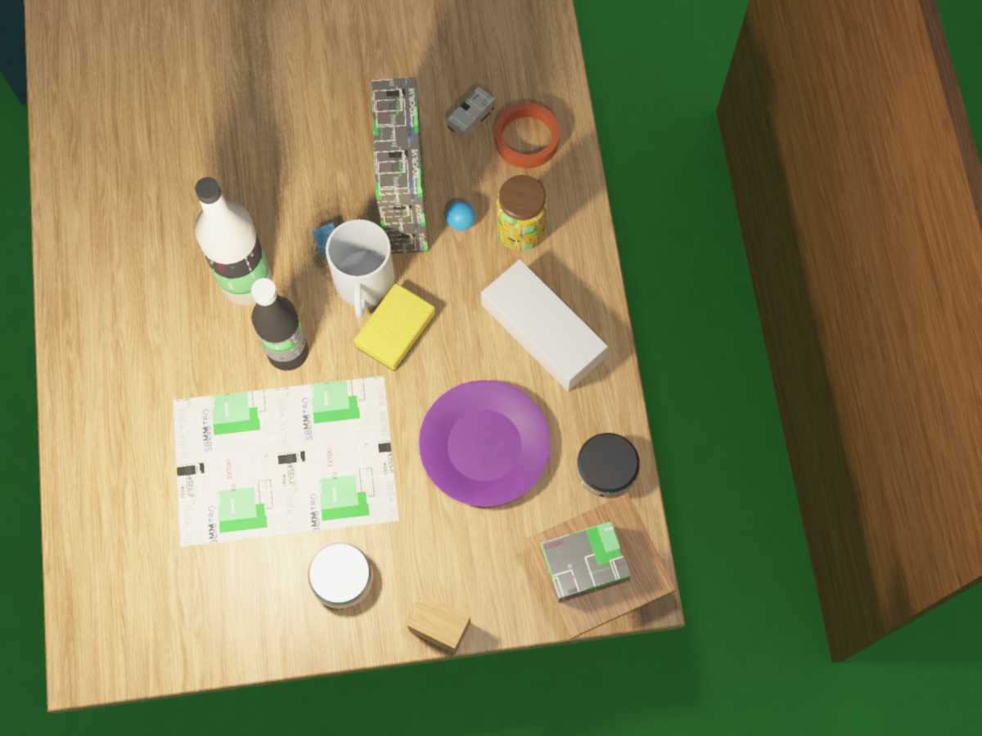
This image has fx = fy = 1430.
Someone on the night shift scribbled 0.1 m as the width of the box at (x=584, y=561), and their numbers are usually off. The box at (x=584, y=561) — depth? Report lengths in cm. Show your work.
Physical span ≈ 9.5 cm
Endpoints: (548, 573), (620, 550)
Span in the image = sqrt((620 - 548)^2 + (573 - 550)^2) = 76 px
Distance = focal length * physical span / span in the image = 1430 * 9.5 / 76 = 178.8 cm
